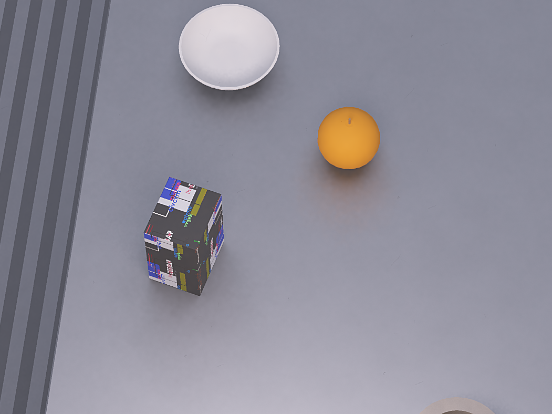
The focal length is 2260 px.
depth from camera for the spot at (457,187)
The distance from the camera to the spot at (457,187) is 2.69 m.
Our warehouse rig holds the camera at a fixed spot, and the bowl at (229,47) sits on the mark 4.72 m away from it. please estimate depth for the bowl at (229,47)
The bowl at (229,47) is at a depth of 4.72 m.
